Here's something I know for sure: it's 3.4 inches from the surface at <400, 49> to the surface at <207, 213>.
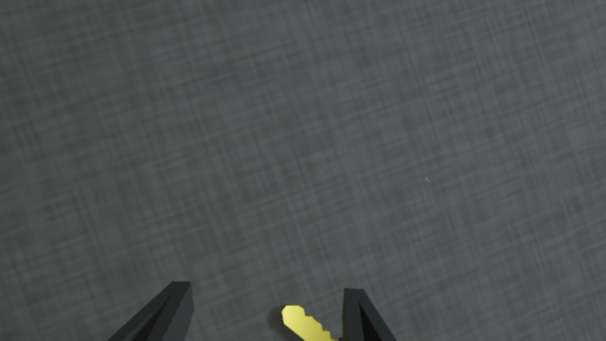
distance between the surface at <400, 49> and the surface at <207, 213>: 3.4 inches
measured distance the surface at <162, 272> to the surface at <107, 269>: 0.6 inches
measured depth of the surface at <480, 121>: 6.2 inches
